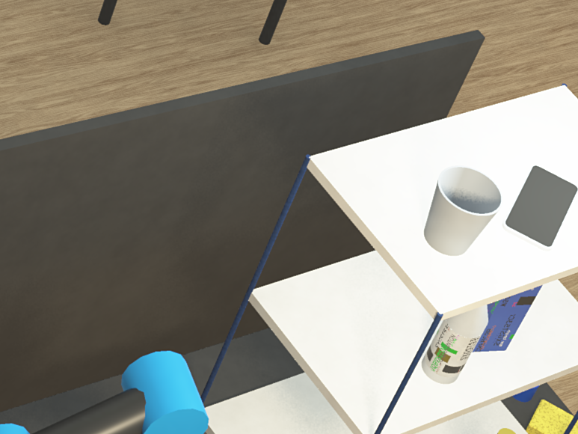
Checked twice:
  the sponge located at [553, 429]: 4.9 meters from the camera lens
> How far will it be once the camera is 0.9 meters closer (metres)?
It works out to 4 meters.
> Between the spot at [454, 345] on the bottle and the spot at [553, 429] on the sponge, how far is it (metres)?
0.68 meters
